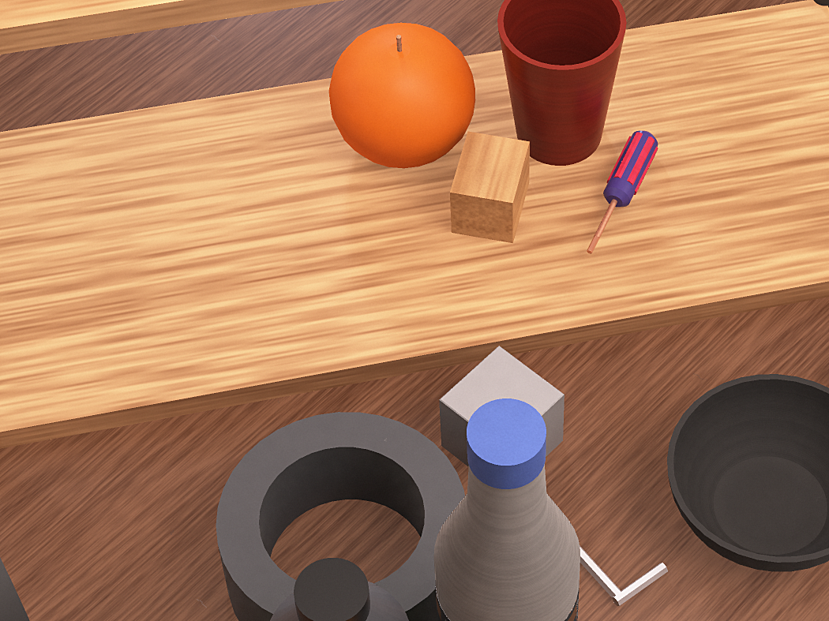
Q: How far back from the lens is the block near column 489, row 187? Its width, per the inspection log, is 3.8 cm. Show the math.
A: Real size = 3.8 cm (as stated)
Edges: (453, 180), (526, 193)
Size in pixels = √((526 - 453)² + (193 - 180)²) = 74 px
Focal length ≈ 2270 px
Distance = focal length × real size / size in pixels = 2270 × 3.8 / 74 = 116.6 cm
